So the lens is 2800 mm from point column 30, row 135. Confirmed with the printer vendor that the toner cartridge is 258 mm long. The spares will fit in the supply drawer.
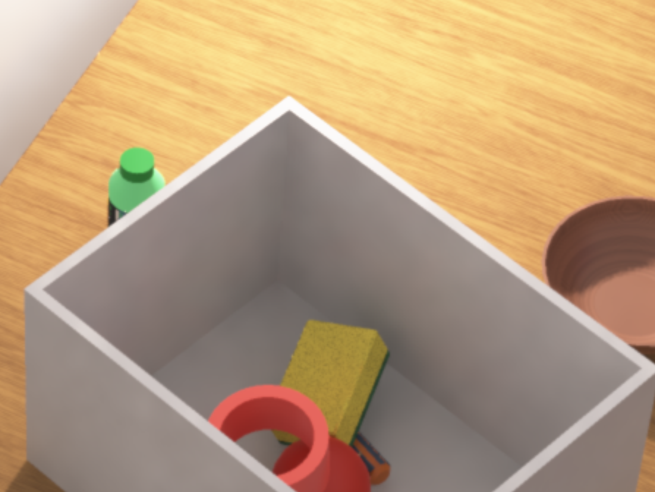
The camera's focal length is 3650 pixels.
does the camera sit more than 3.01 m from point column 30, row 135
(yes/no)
No
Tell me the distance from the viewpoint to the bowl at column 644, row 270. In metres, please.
2.62 m
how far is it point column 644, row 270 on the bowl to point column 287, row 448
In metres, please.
0.34 m
